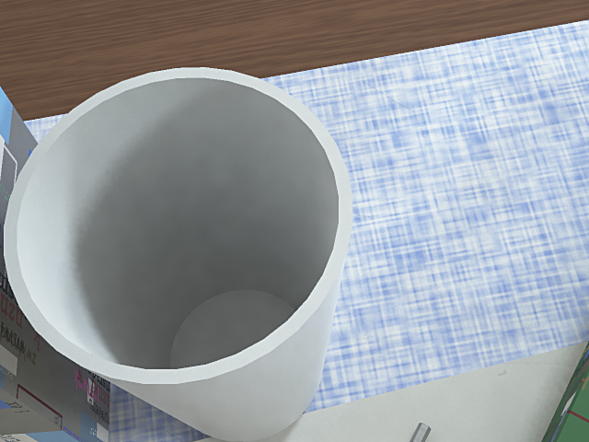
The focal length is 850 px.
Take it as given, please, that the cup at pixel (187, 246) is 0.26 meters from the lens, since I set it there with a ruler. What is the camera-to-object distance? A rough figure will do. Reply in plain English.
The camera is 0.26 meters from the cup at pixel (187, 246).
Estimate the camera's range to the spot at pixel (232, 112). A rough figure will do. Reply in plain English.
0.21 meters from the camera.
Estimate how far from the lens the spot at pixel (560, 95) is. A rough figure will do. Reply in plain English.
The depth is 0.32 meters.
